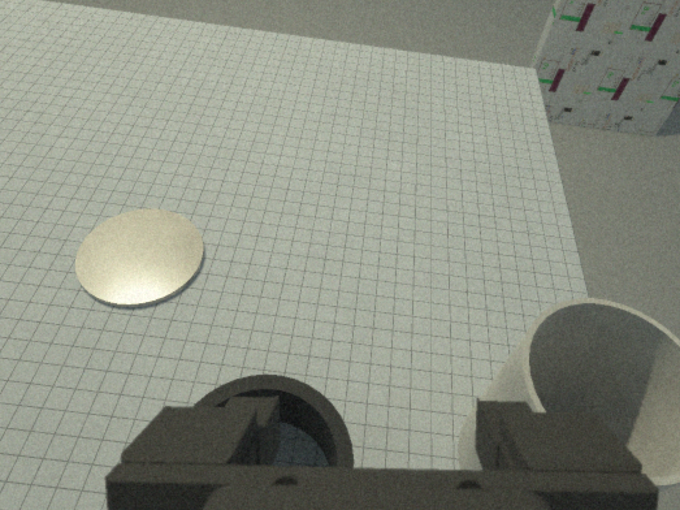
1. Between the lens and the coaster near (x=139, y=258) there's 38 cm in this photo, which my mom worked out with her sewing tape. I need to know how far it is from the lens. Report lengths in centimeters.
38cm
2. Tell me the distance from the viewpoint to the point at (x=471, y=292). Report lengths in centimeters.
38.6cm
